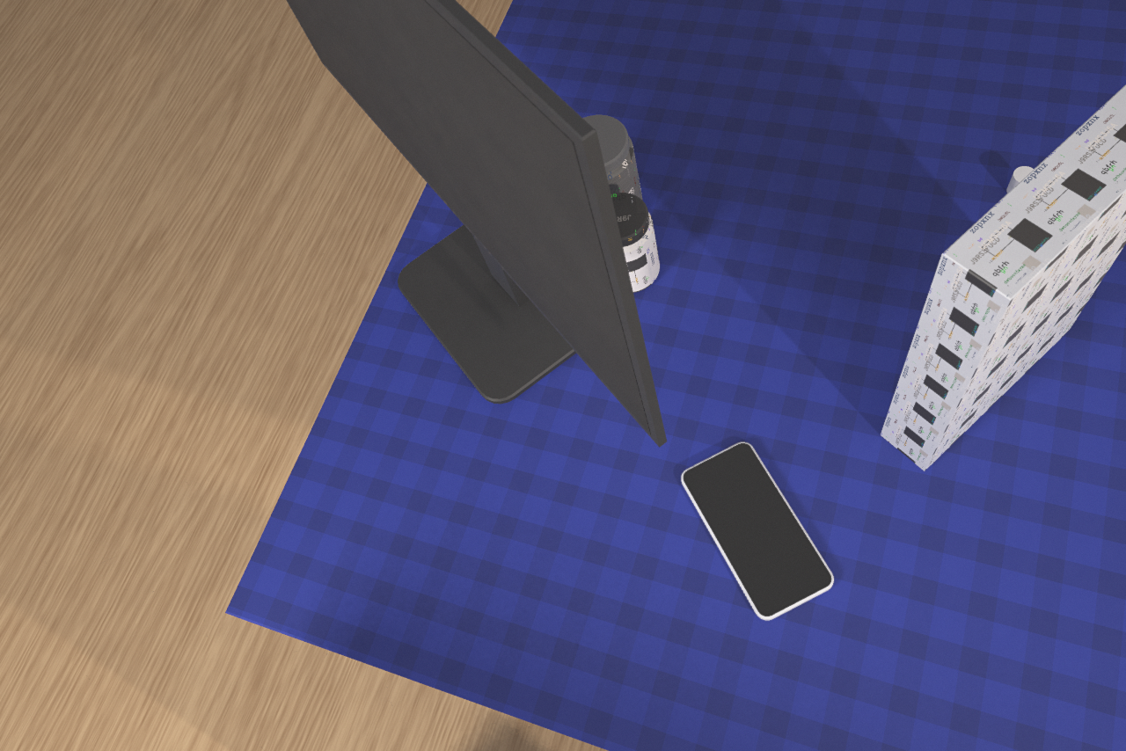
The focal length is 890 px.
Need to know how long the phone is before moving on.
155 mm.
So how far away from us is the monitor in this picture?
606 mm.
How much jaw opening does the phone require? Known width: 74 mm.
74 mm.
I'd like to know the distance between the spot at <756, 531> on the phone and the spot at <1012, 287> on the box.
340 mm.
